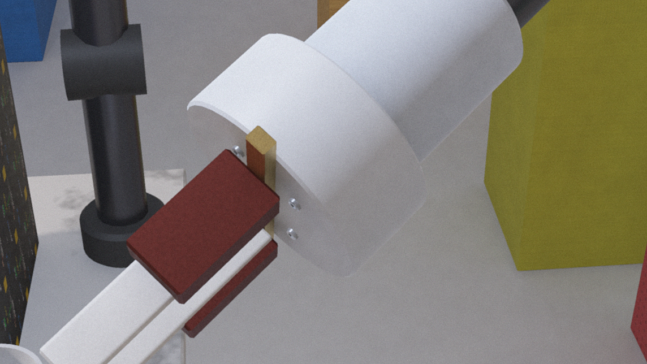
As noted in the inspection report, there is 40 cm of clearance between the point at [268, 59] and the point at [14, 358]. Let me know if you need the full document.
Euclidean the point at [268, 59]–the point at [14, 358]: 40 cm
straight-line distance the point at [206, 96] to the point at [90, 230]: 58 cm
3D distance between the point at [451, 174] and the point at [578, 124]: 51 cm
